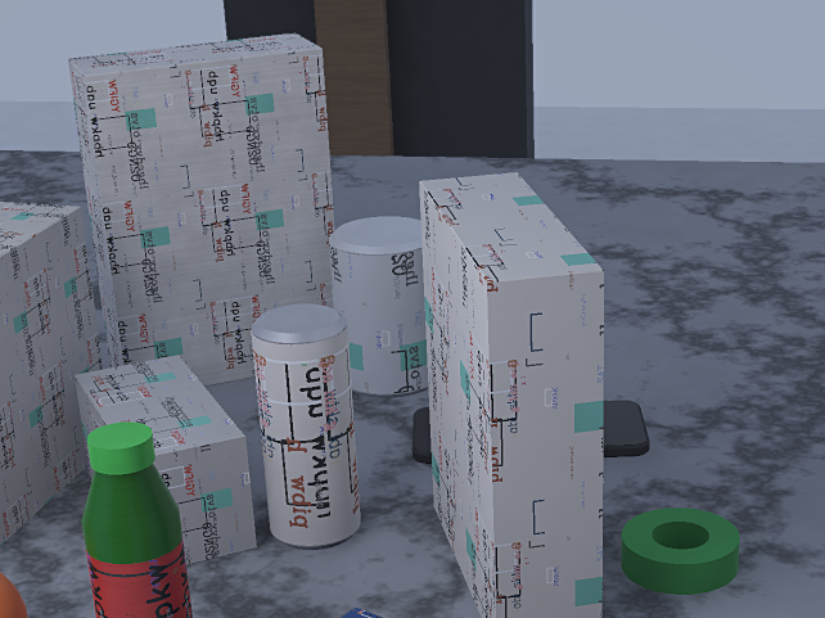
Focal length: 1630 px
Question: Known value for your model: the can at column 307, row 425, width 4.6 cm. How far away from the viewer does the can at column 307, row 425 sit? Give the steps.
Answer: True span ≈ 4.6 cm (as stated)
Endpoints: (261, 430), (354, 423)
Span in the image = √((354 − 261)² + (430 − 423)²) = 93 px
Distance from the camera = focal length × true span ÷ span in the image = 1630 × 4.6 ÷ 93 = 80.6 cm
